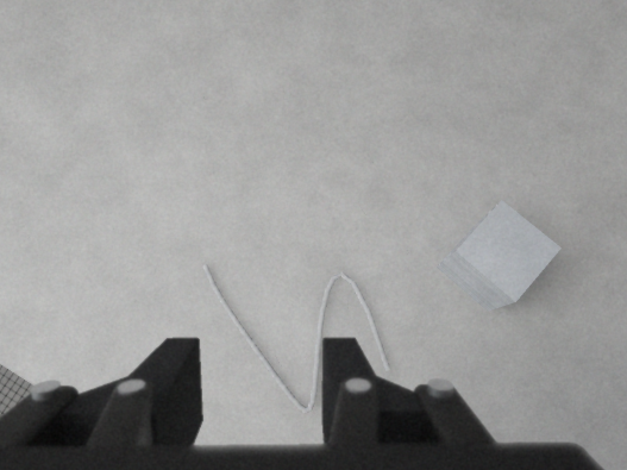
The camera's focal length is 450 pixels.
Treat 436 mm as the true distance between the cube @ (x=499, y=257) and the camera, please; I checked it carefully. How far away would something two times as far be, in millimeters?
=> 872 mm
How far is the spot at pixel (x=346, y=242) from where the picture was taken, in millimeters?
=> 518 mm
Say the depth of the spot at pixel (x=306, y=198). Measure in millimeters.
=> 534 mm
